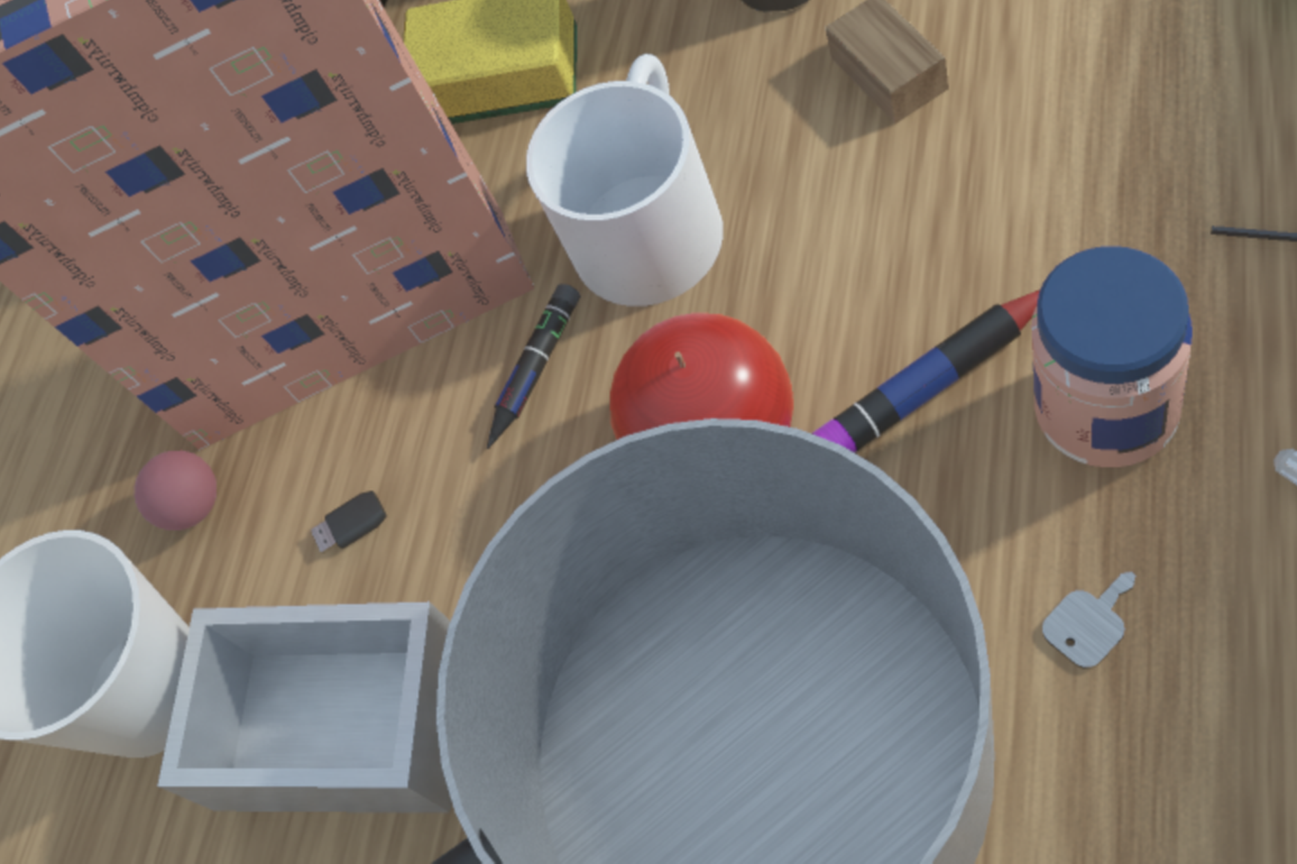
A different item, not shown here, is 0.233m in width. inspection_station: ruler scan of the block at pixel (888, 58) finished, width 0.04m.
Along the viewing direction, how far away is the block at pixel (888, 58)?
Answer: 0.763m.
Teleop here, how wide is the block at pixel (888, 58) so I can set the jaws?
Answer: 0.04m.
